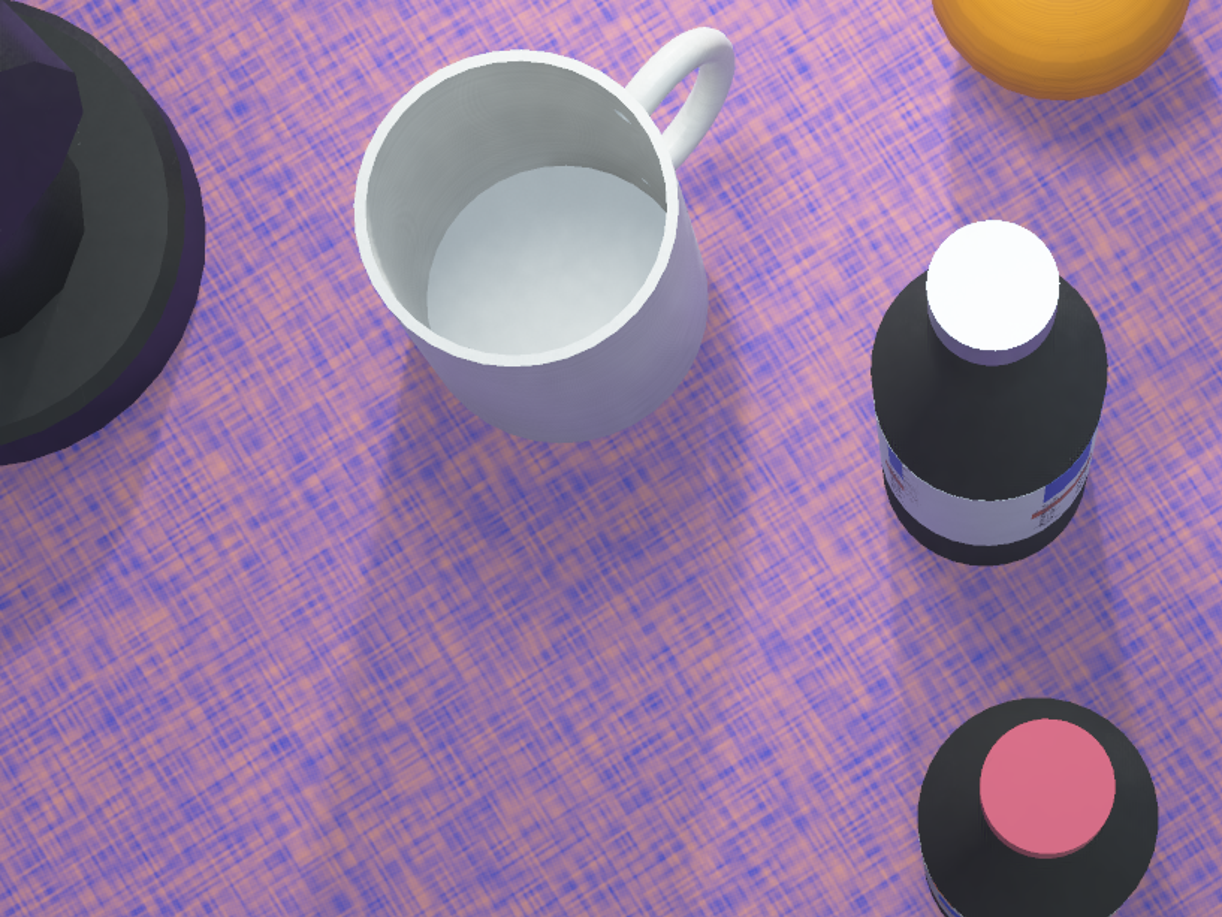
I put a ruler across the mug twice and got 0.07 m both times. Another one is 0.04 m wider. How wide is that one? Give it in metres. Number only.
0.11
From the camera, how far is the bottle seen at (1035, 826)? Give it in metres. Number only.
0.592
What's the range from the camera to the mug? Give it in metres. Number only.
0.785
